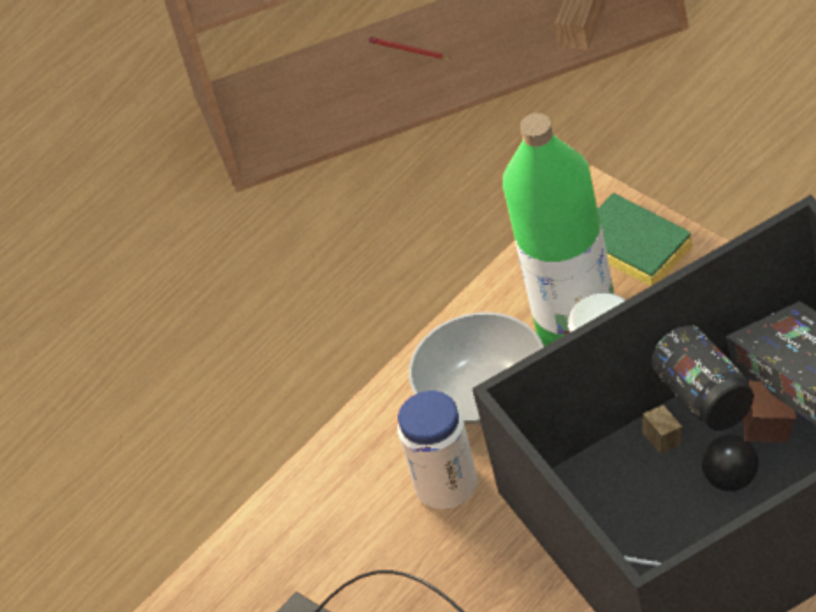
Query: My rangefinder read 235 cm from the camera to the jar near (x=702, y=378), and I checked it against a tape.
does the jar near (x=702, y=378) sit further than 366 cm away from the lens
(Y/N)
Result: N
